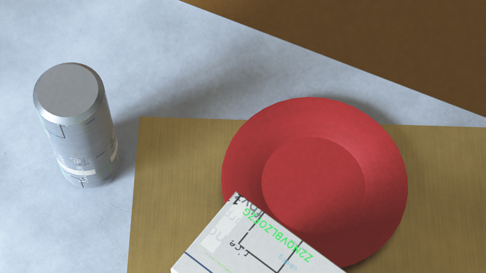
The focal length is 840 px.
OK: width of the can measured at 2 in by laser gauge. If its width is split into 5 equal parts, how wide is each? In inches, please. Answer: It works out to 0.4 in.
